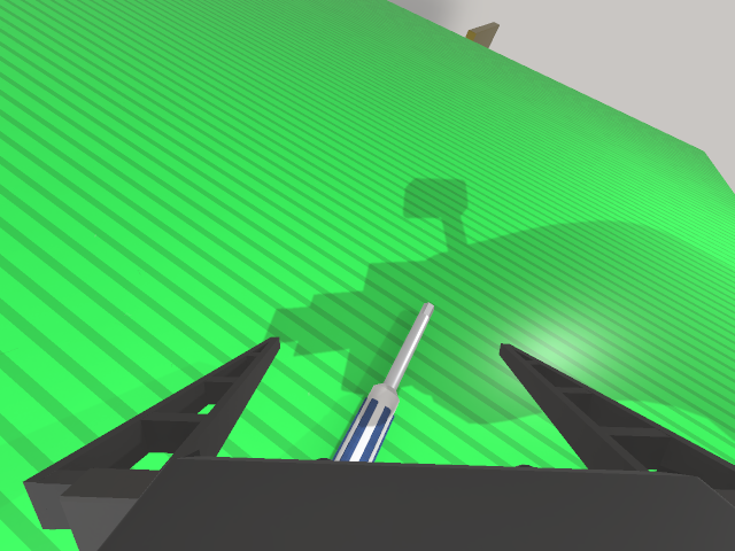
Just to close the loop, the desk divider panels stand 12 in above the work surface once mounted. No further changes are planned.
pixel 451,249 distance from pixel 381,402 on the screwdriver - 5.4 in
